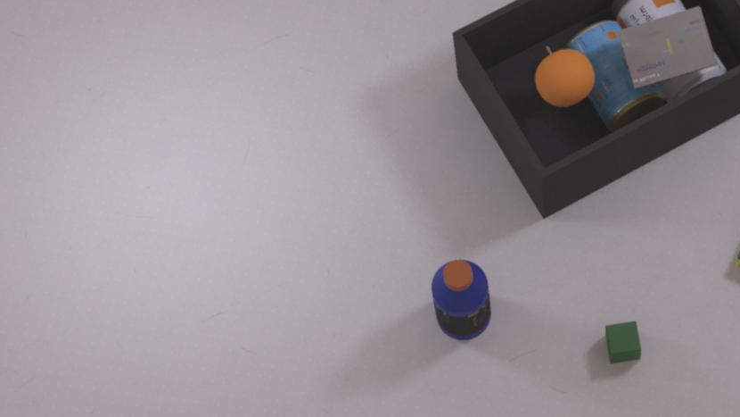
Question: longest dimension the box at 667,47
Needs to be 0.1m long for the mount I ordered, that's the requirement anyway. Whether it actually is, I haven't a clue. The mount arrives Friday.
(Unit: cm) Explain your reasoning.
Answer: Depth ≈ 240.6 cm
Endpoints: (626, 59), (708, 35)
Size in pixels = sqrt((708 - 626)^2 + (59 - 35)^2) = 85 px
Focal length ≈ 2190 px
Physical size = depth * size in pixels / focal length = 240.6 * 85 / 2190 = 9.3 cm
